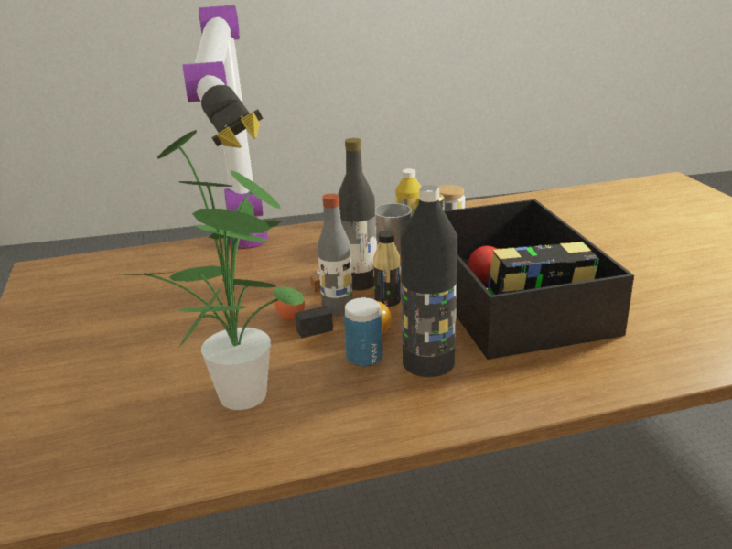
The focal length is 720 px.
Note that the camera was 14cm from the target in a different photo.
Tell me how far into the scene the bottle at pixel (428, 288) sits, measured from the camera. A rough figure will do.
Relative to the camera, the bottle at pixel (428, 288) sits at a depth of 110cm.

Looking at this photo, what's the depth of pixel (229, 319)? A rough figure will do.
The scene depth at pixel (229, 319) is 107cm.

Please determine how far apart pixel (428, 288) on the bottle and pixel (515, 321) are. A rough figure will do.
Taking depth into account, pixel (428, 288) on the bottle and pixel (515, 321) are 19cm apart.

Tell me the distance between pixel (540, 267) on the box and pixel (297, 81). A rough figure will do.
The distance from pixel (540, 267) on the box to pixel (297, 81) is 258cm.

